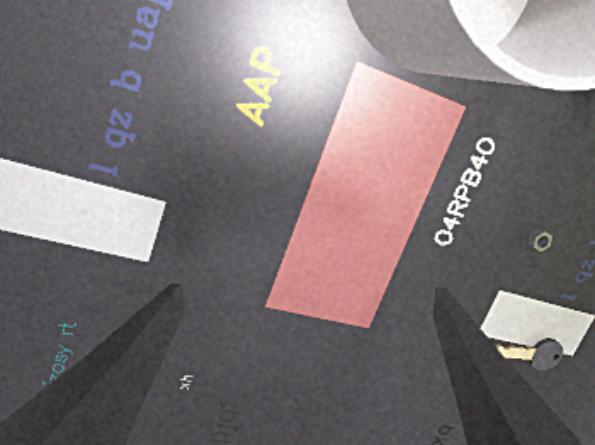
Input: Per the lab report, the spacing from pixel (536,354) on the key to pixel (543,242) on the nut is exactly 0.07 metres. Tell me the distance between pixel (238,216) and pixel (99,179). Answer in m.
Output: 0.055 metres.
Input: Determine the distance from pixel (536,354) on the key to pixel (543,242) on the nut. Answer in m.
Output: 0.07 metres.
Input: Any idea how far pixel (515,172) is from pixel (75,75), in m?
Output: 0.191 metres.
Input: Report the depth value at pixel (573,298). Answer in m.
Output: 0.233 metres.
